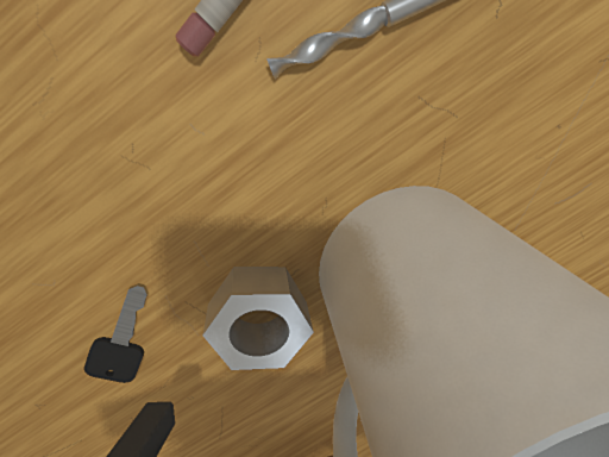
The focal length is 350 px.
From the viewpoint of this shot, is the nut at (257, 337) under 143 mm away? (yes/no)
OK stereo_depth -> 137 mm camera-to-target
Yes
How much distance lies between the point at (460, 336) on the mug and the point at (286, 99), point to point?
81 mm
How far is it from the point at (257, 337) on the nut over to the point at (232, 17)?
108 mm
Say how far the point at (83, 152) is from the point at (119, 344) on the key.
74 mm
